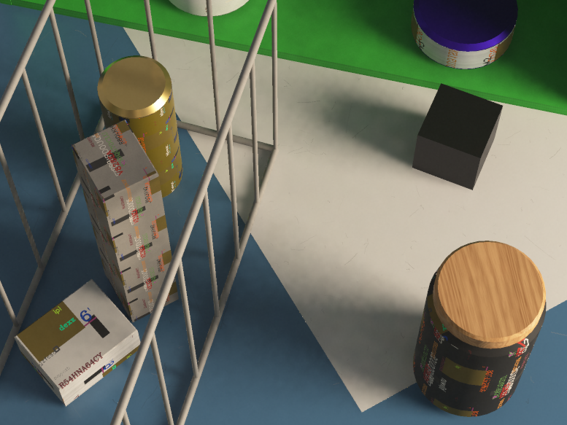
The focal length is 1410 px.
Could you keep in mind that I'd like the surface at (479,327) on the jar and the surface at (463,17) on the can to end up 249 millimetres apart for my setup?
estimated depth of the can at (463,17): 1139 millimetres.
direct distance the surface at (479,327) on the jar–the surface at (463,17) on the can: 328 millimetres.
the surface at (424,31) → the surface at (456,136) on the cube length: 106 millimetres.
